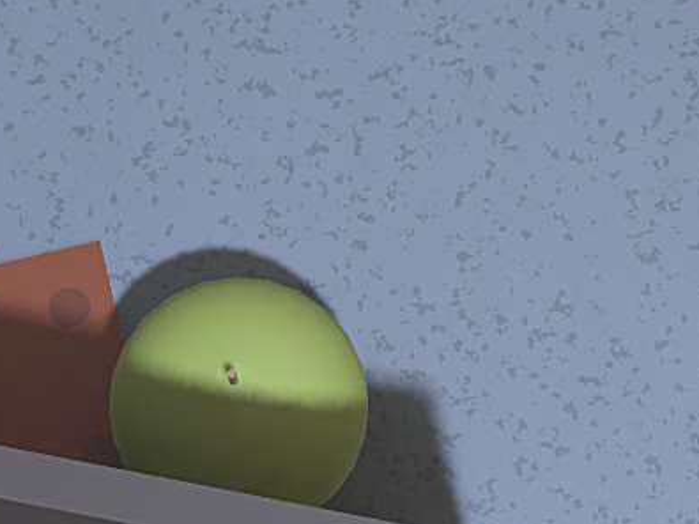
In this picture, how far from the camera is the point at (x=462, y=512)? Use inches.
~42.4in
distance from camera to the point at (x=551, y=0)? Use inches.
~43.9in
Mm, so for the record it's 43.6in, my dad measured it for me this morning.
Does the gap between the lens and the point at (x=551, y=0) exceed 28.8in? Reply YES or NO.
YES
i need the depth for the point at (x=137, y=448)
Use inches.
~40.1in
